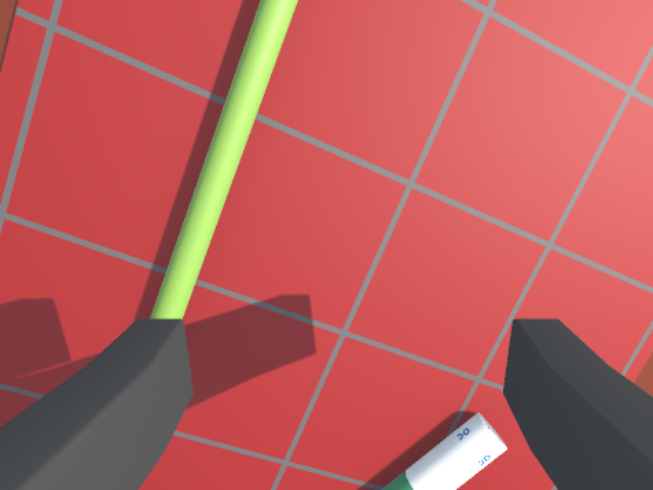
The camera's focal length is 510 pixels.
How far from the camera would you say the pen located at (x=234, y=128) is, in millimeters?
roughly 132 mm

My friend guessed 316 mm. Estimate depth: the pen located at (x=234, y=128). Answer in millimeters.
roughly 132 mm

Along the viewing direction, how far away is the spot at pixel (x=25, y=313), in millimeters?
roughly 146 mm

